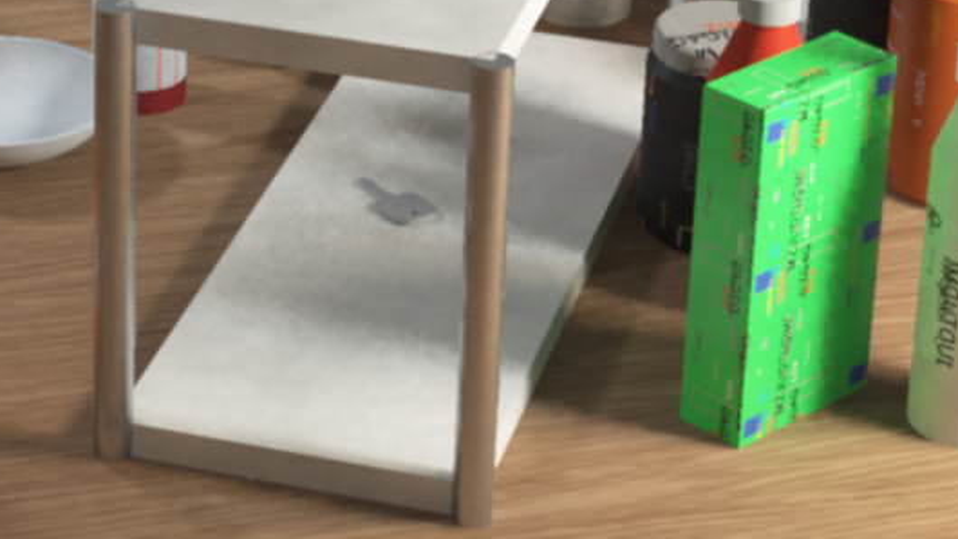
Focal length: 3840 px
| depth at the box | 176 centimeters |
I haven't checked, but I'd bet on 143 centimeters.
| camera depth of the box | 176 centimeters |
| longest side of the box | 18 centimeters |
